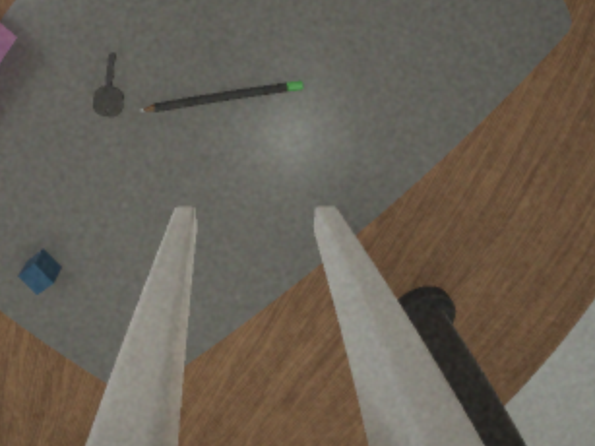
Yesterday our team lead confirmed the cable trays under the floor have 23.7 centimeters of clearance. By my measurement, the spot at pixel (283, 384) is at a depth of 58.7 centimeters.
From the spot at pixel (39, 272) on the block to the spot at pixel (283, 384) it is 36.2 centimeters.
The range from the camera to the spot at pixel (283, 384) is 58.7 centimeters.
